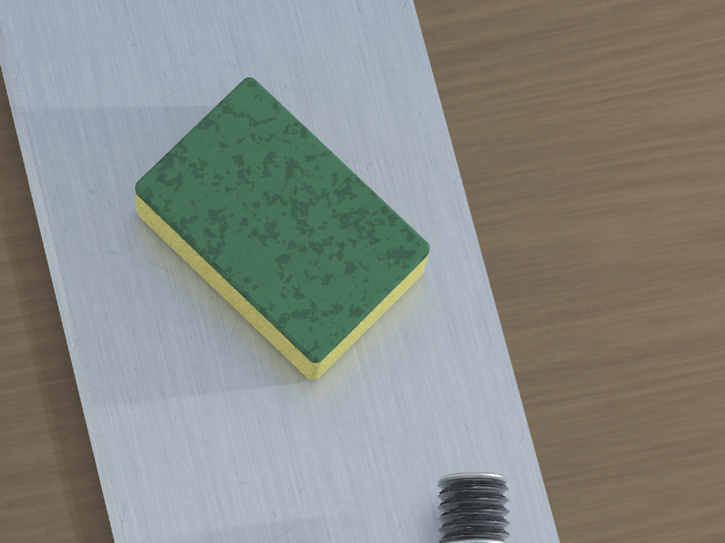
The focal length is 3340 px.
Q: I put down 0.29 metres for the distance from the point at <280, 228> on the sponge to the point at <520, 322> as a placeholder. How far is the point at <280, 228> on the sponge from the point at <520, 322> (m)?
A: Just about 0.31 metres.
